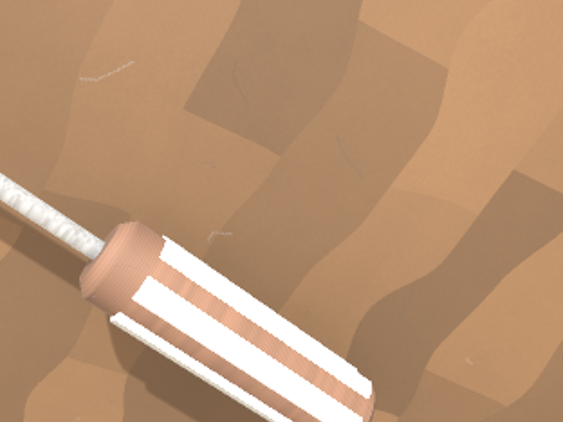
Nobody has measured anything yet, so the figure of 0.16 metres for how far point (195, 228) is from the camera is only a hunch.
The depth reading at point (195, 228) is 0.14 metres.
